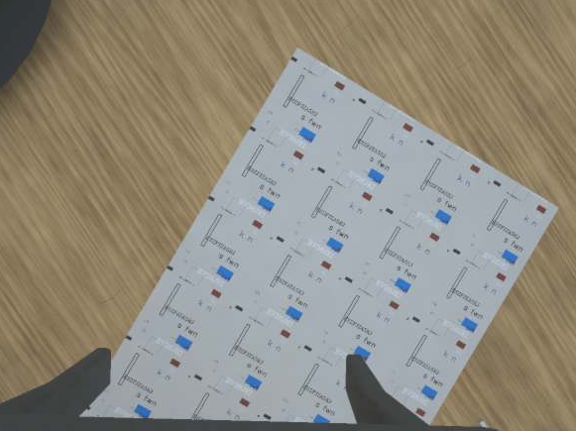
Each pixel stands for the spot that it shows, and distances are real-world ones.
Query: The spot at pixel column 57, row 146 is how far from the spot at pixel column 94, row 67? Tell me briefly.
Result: Around 5.7cm, point to point.
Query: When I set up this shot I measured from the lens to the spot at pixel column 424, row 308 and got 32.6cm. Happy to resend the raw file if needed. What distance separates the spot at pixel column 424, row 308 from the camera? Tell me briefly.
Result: 32.6cm.
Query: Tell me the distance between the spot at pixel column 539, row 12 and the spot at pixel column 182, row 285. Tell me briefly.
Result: It comes to 30.5cm.
